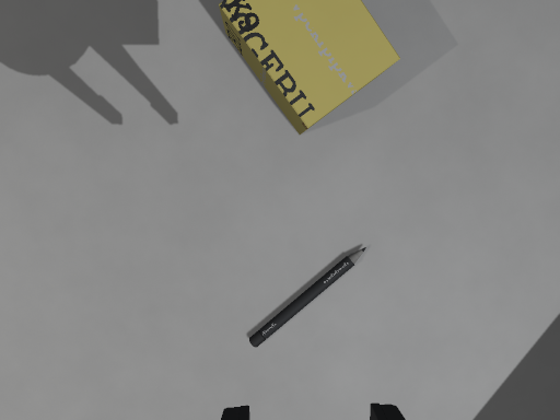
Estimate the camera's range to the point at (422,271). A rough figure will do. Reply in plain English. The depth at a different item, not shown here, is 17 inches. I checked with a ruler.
12 inches from the camera.
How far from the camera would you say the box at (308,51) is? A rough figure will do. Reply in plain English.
Looks like 10 inches.
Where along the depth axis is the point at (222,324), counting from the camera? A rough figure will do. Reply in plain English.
12 inches.
